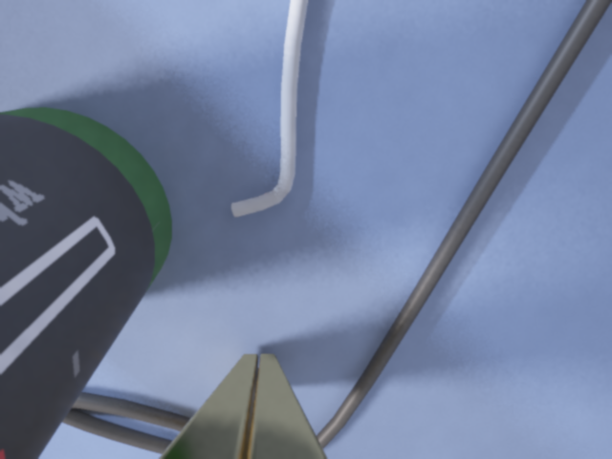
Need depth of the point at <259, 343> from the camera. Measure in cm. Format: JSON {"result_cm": 12.8}
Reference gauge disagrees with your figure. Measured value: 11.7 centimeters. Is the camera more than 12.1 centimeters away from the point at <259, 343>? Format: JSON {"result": false}
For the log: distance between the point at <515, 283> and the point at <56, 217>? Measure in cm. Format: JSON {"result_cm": 10.9}
